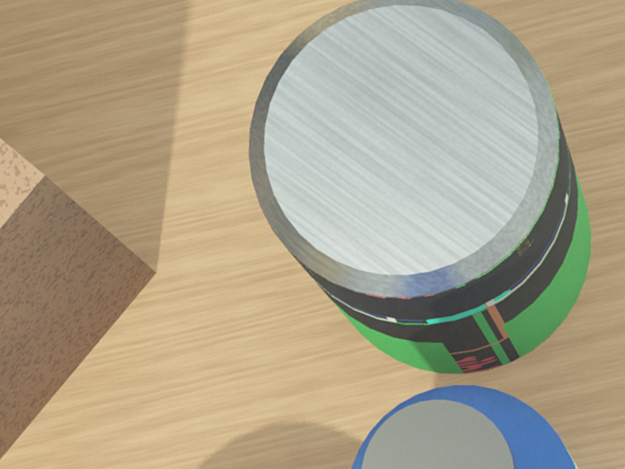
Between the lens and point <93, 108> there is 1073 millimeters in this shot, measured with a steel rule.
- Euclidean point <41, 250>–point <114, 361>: 121 millimeters
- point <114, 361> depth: 1055 millimeters
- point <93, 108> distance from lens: 1073 millimeters
